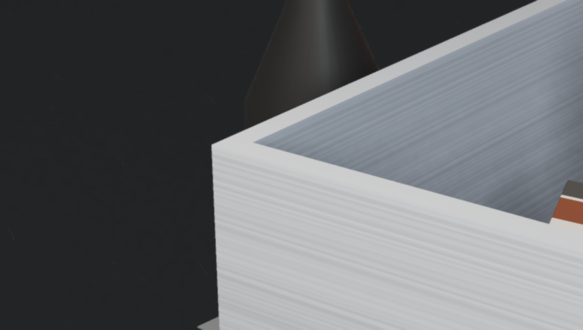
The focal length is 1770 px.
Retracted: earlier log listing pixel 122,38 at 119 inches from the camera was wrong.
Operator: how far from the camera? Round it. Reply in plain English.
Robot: That's 151 inches.
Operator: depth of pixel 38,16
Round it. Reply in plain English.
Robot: The camera is 157 inches from pixel 38,16.
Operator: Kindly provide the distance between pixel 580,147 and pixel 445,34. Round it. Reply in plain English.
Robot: Straight line: 112 inches.
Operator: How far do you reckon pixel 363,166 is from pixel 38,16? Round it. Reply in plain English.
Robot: Straight line: 128 inches.
